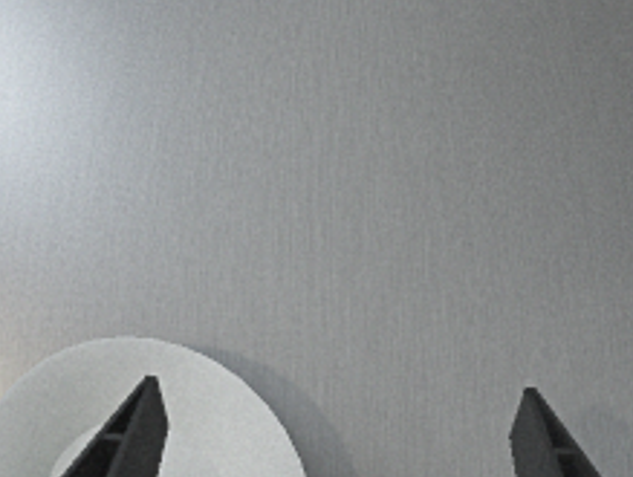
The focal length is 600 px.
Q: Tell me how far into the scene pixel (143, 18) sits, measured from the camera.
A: approximately 13in
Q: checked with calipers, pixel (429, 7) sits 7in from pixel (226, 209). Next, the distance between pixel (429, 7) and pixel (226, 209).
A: 7in
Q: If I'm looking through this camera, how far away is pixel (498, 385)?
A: approximately 11in
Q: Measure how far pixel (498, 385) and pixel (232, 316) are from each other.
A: approximately 5in
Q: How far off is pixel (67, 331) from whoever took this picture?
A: approximately 11in
